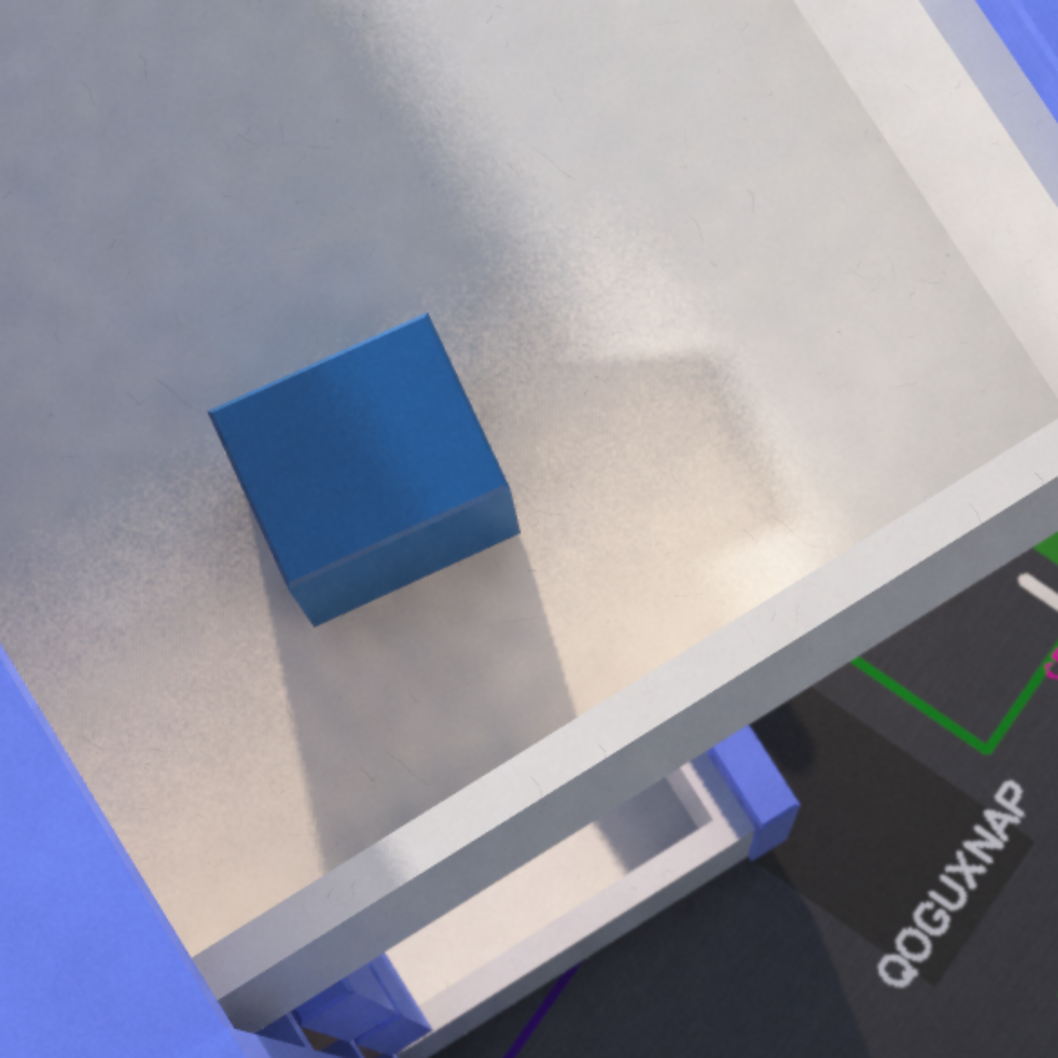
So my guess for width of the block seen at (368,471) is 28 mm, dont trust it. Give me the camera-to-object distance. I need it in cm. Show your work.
Actual size ≈ 4.2 cm
Edge pixels: (256, 521), (479, 420)
Apparent size = √((479 - 256)² + (521 - 420)²) = 245 px
Focal length ≈ 3010 px
Depth = focal length × actual size / apparent size = 3010 × 4.2 / 245 = 51.6 cm
